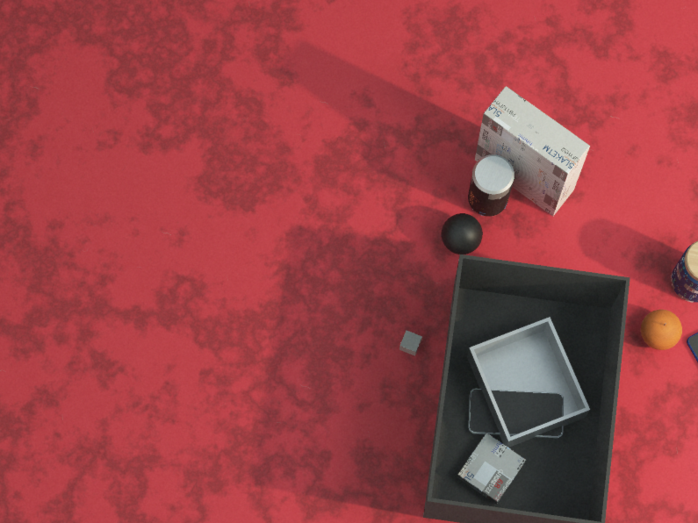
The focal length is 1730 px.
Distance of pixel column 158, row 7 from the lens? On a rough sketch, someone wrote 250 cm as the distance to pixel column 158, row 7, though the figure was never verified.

293 cm

